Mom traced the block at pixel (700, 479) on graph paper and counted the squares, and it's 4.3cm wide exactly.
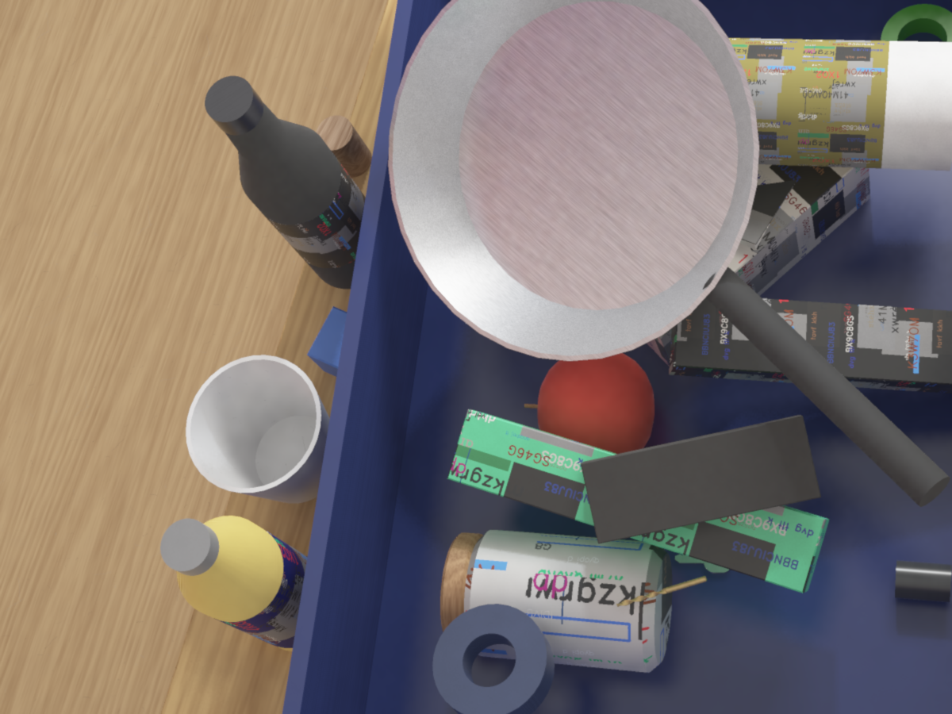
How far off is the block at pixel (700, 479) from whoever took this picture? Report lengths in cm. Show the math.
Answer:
Physical size = 4.3 cm (from the question)
Edge pixels: (691, 438), (709, 520)
Size in the image = √((709 - 691)² + (520 - 438)²) = 84 px
Focal length ≈ 1650 px
Depth = focal length × physical size / size in the image = 1650 × 4.3 / 84 = 84.5 cm
